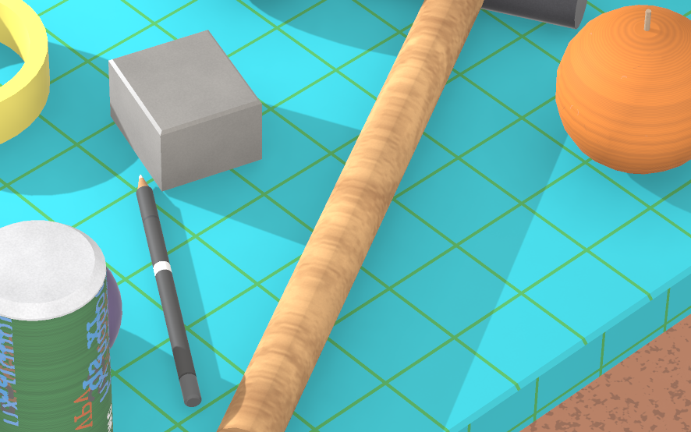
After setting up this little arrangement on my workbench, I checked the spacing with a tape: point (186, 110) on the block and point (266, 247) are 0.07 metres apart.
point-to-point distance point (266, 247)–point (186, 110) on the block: 0.07 metres
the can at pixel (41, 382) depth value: 1.43 metres
